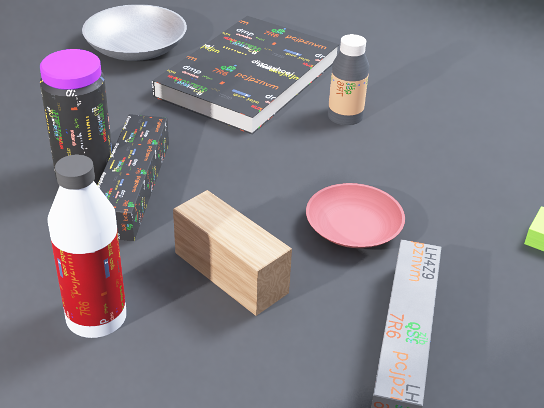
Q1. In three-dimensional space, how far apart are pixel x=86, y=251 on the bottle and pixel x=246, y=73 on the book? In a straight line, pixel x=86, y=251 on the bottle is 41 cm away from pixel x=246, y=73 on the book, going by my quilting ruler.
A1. 41 cm.

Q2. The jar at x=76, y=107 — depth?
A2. 74.1 cm.

